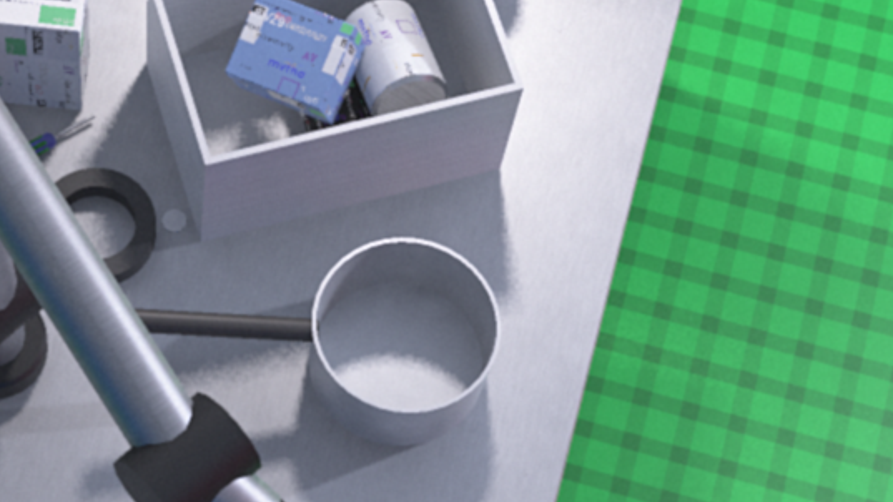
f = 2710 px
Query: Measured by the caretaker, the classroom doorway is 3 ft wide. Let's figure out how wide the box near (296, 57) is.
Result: 0.3 ft
